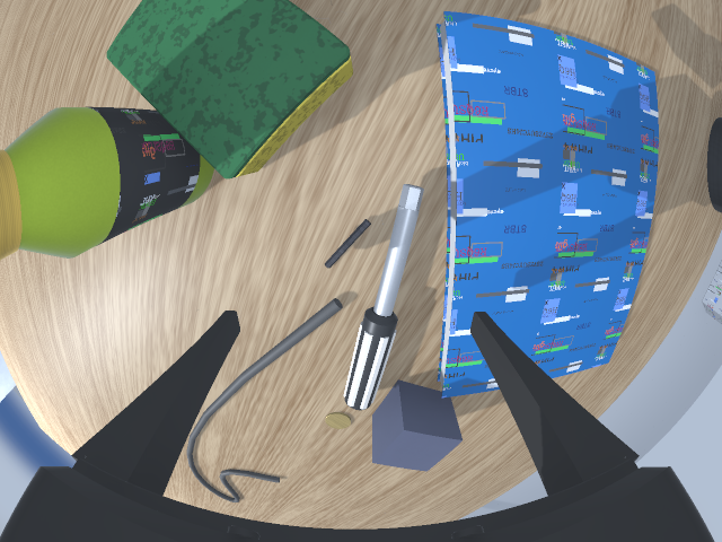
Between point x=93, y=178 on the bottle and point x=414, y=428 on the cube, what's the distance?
0.178m
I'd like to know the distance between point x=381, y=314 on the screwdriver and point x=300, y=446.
0.158m
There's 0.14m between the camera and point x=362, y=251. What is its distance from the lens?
0.14m
